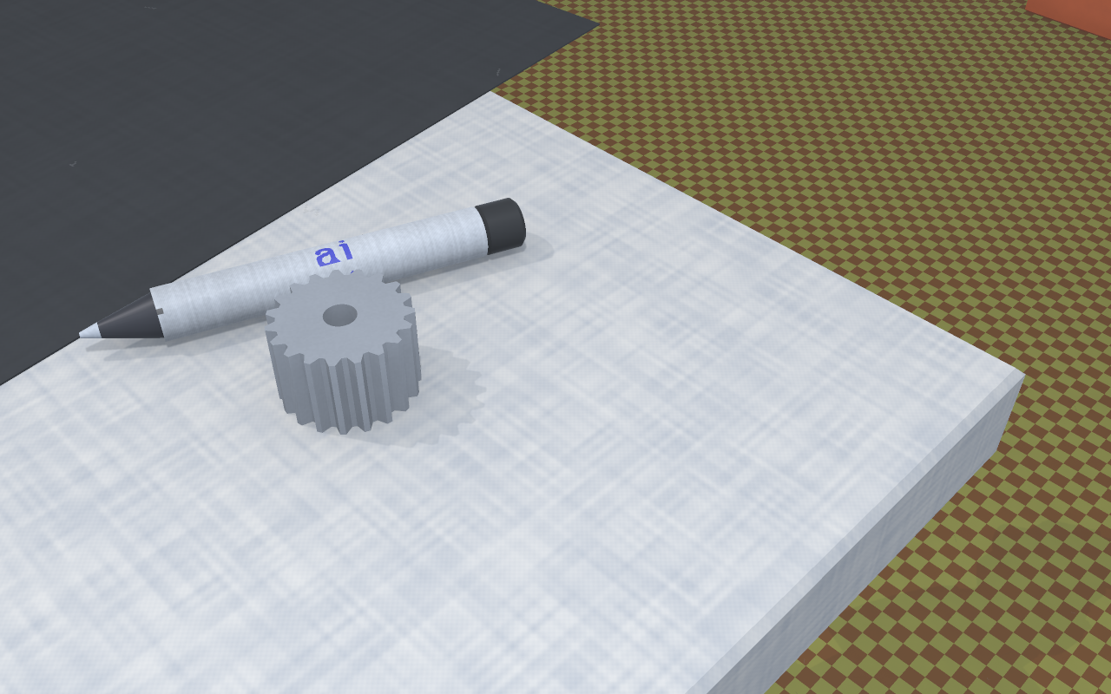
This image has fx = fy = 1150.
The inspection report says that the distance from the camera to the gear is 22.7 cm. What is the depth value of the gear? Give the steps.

Depth = 22.7 cm (your figure)
So the depth is 22.7 cm.
